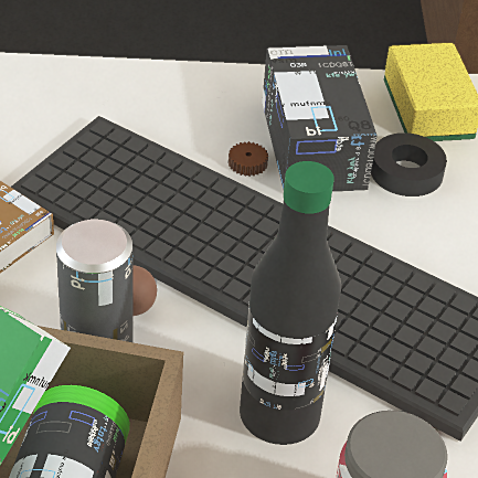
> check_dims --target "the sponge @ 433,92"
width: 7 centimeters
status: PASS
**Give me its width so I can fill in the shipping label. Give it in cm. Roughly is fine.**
7 centimeters

